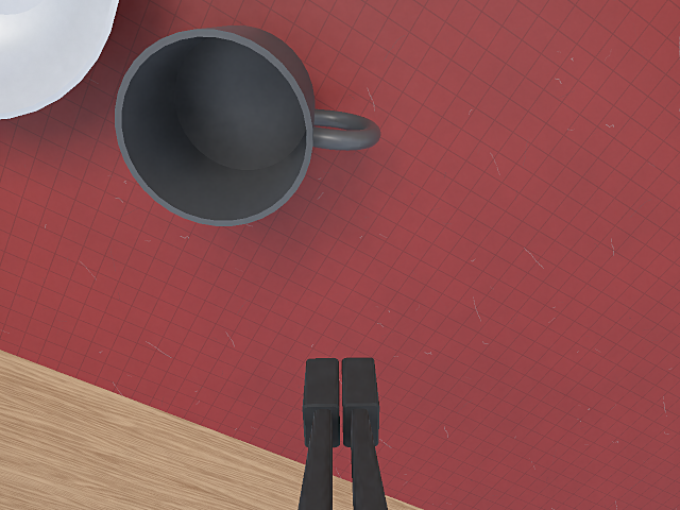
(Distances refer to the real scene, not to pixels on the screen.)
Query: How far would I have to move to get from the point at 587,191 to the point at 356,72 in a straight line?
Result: 0.181 meters
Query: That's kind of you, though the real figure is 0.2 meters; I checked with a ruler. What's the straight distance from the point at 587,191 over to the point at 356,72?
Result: 0.2 meters
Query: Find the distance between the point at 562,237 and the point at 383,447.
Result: 0.266 meters
